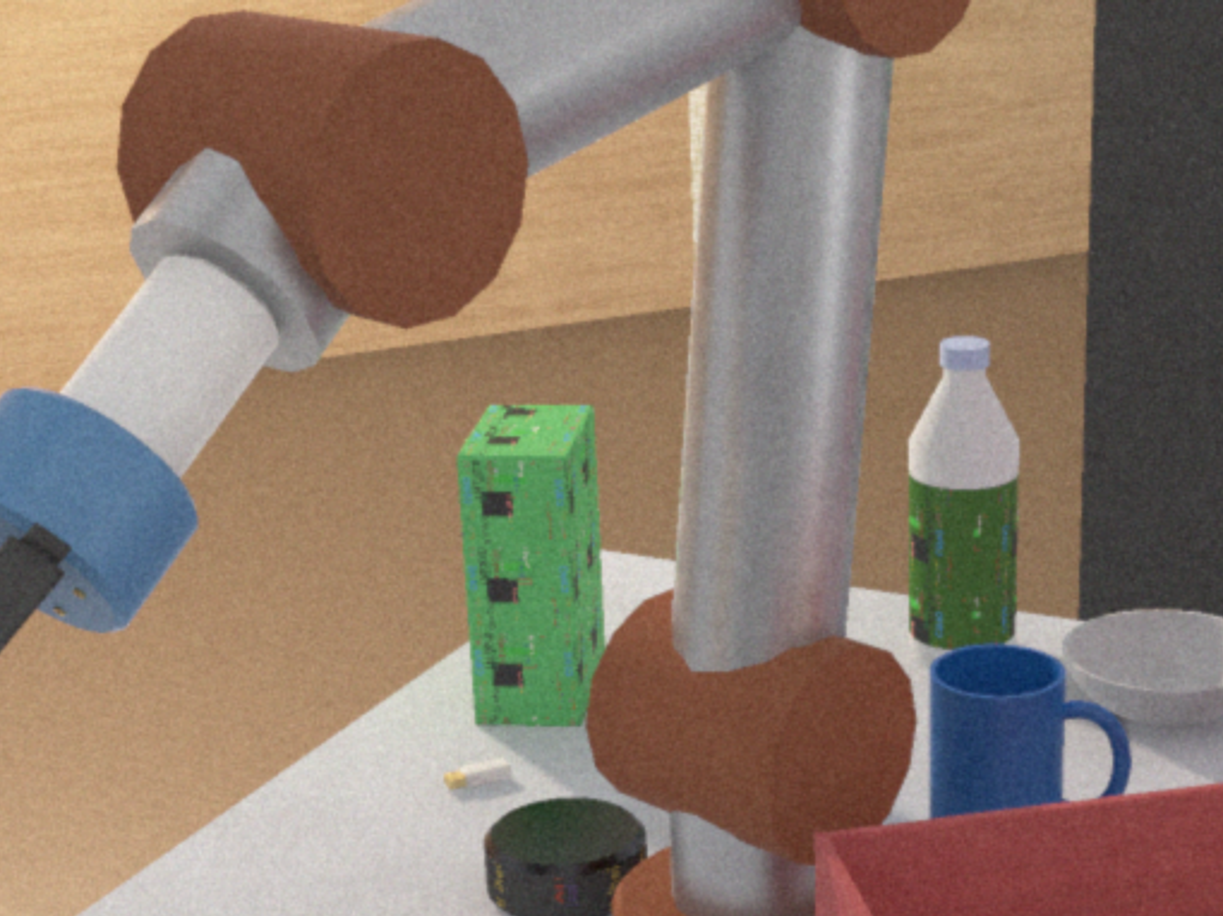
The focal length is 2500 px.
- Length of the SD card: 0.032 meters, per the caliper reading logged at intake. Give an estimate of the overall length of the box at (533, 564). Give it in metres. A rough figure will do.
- 0.2 meters
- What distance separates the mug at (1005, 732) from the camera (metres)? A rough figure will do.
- 1.3 meters
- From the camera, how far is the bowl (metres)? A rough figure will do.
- 1.6 meters
